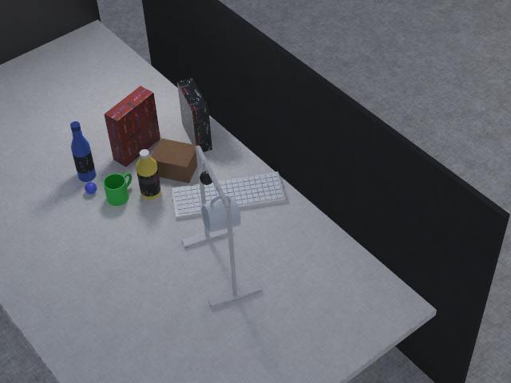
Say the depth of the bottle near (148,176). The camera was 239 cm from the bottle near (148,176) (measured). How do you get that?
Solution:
Depth ~ 239.0 cm (given)
So the depth is 239.0 cm.
